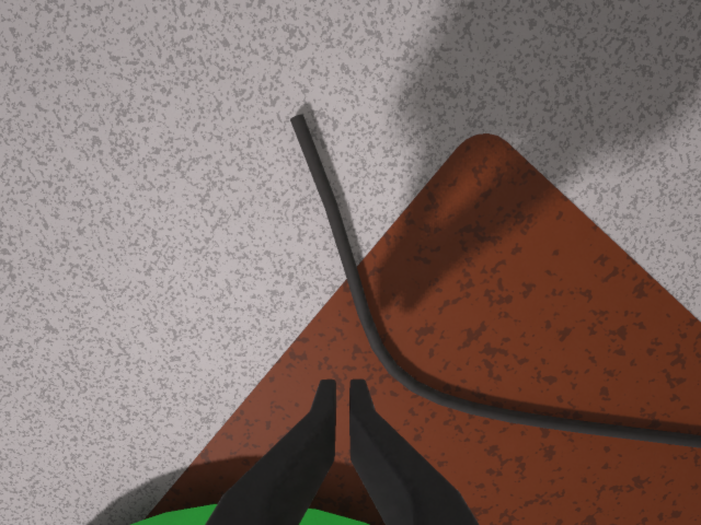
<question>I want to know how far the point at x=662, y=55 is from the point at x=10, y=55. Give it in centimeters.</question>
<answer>24.7 cm</answer>
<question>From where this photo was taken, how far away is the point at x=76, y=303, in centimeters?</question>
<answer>14.5 cm</answer>
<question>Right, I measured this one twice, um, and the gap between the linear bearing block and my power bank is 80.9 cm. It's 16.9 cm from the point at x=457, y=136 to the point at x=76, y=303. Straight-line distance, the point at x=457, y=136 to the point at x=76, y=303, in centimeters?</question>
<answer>16.9 cm</answer>
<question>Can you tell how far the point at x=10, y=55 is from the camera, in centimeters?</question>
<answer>11.9 cm</answer>
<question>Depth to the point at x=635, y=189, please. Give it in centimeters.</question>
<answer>12.8 cm</answer>
